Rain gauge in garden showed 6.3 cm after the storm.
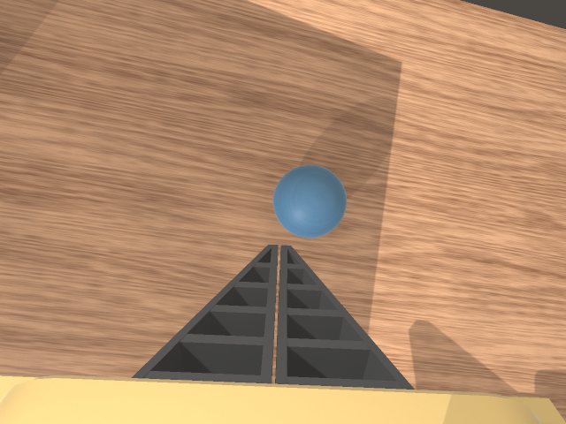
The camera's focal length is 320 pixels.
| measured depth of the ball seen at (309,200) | 22 cm |
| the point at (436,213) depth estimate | 29.5 cm |
